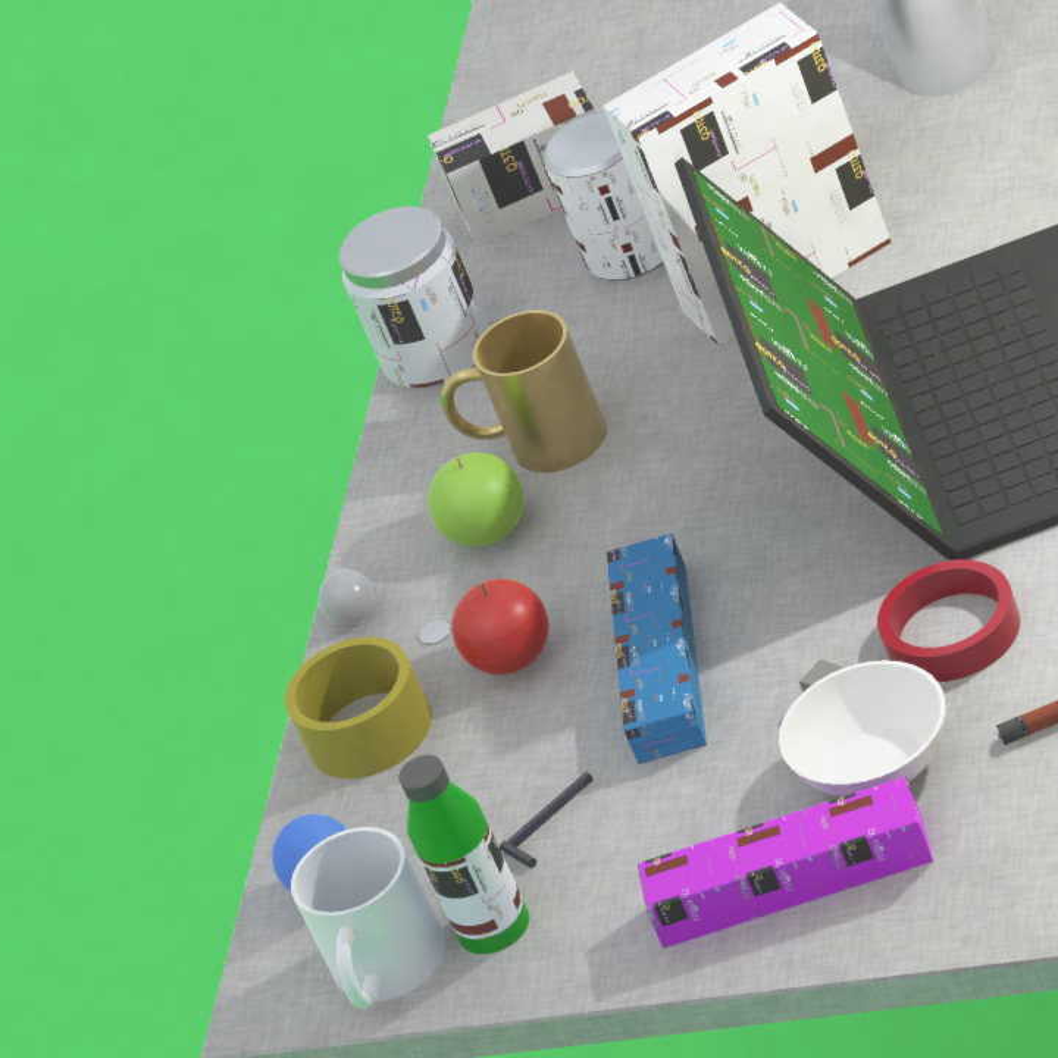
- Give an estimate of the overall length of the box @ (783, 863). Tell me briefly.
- around 19cm
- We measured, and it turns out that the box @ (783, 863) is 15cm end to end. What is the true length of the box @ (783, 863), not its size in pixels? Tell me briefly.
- It's 15cm long.
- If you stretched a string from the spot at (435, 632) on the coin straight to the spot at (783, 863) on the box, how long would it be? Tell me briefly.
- I get 35cm.
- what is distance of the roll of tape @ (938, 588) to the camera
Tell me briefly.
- Depth: 269cm.
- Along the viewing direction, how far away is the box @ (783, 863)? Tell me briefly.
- The depth is 253cm.
